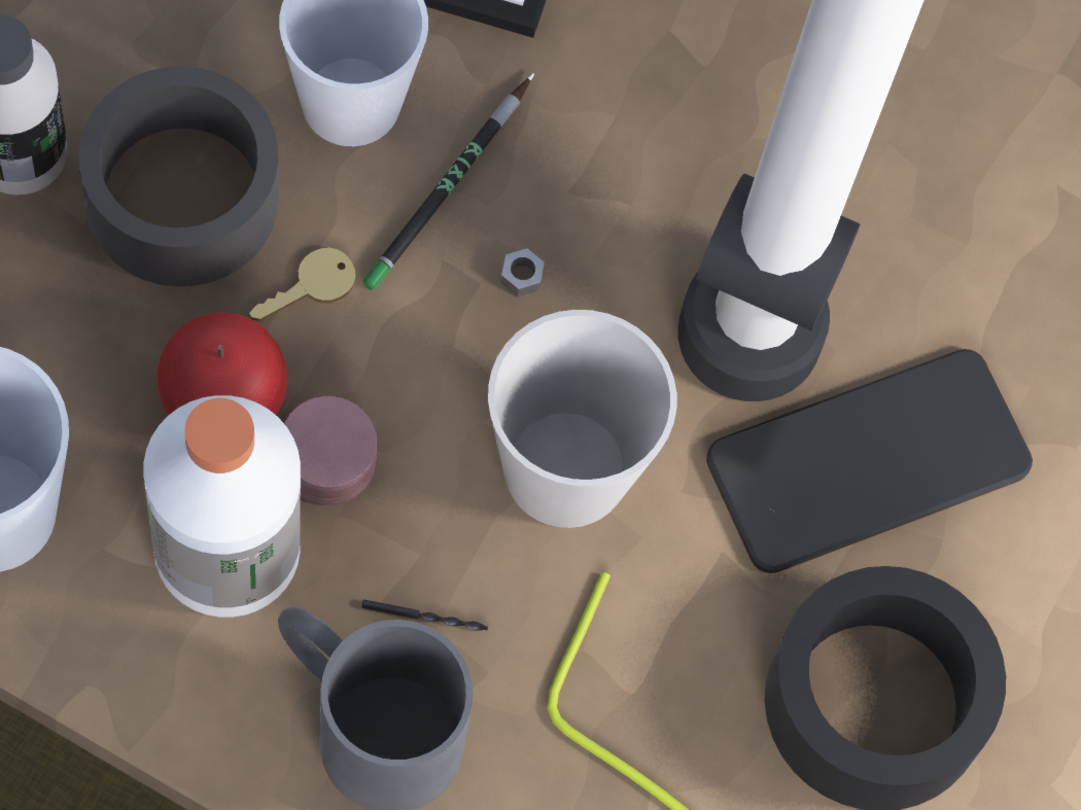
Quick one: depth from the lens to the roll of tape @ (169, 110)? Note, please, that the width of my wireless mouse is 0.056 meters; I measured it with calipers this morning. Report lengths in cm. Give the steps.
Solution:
Actual size: about 9.5 cm
Edges: (80, 177), (278, 177)
Size in the image = 278 - 80 = 198 px
Focal length: about 3250 px
Distance from the camera = focal length * actual size / size in the image = 3250 * 9.5 / 198 = 155.9 cm
